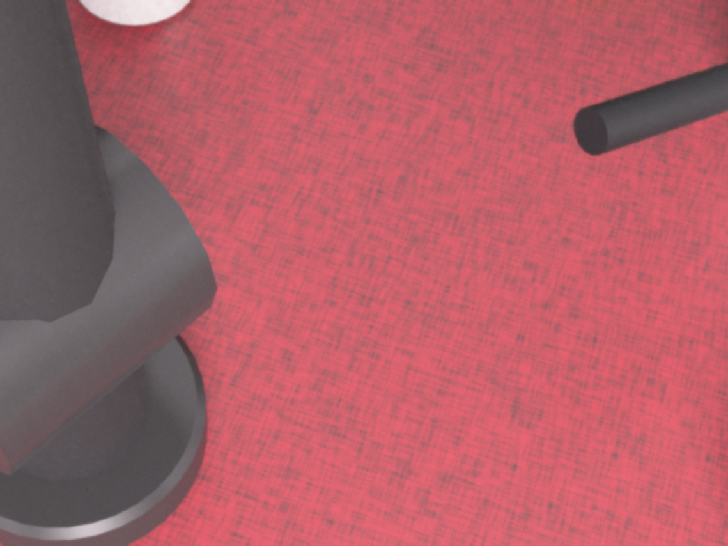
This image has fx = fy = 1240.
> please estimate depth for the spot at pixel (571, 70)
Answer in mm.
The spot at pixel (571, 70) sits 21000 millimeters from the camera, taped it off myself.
About 737 millimeters, going by the photo. Is 21000 millimeters a typo?
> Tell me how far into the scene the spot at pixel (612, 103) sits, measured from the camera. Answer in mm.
around 541 millimeters
